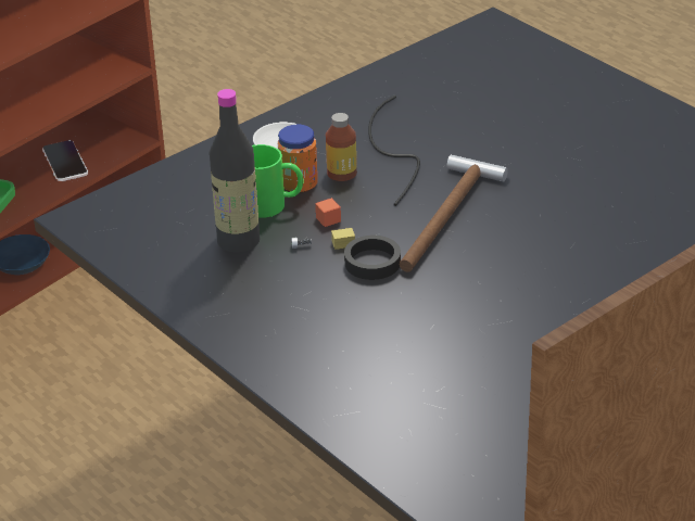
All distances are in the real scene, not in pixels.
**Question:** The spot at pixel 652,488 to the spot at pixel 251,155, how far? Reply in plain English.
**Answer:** Just about 0.94 metres.

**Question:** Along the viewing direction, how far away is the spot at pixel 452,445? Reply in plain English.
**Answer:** Its depth is about 2.65 metres.

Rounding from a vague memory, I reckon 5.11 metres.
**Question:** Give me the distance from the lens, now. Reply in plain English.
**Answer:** The camera is 2.65 metres from the spot at pixel 452,445.

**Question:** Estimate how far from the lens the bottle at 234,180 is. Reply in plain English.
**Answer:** Around 2.97 metres.

